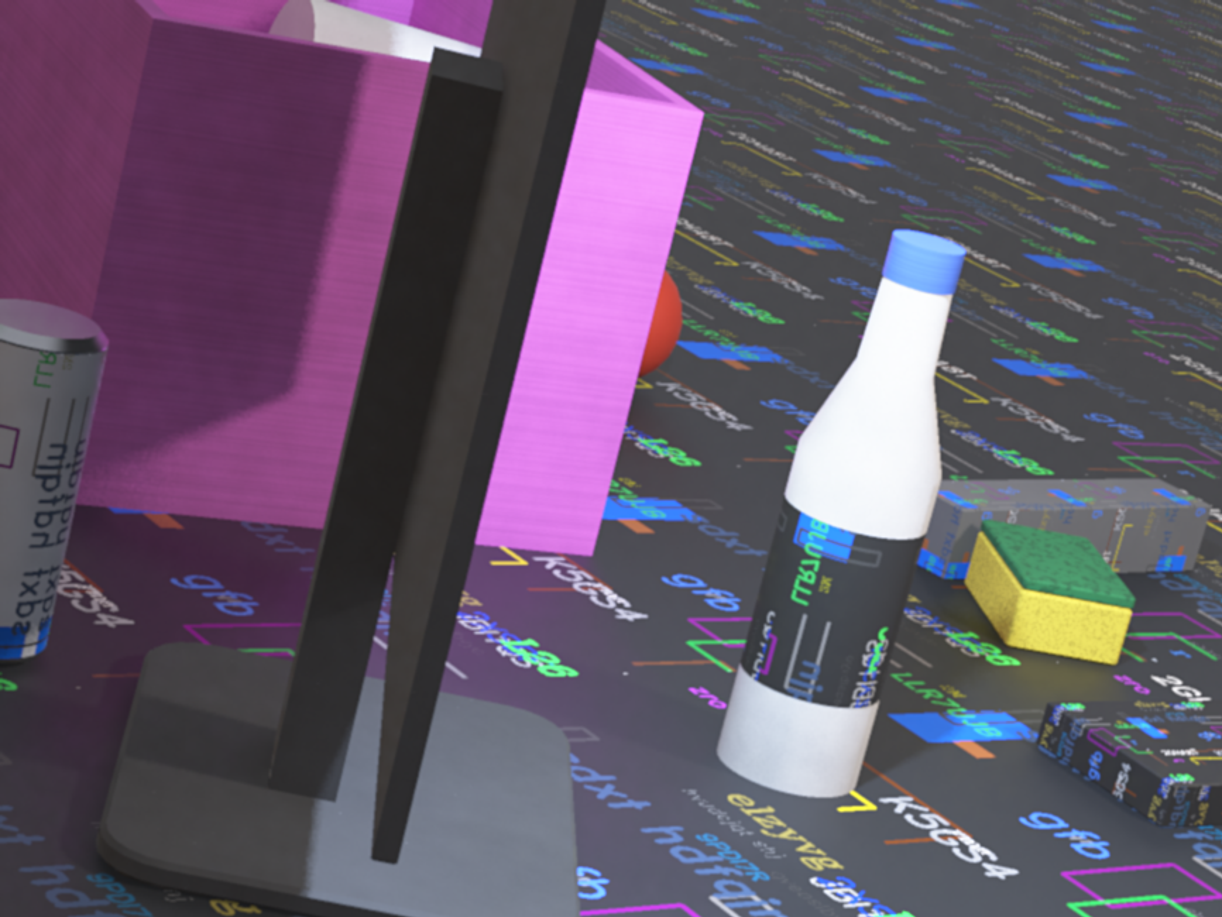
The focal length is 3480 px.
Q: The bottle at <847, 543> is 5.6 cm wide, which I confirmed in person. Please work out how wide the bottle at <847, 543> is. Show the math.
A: Real size ≈ 5.6 cm (your figure)
So the width is 5.6 cm.
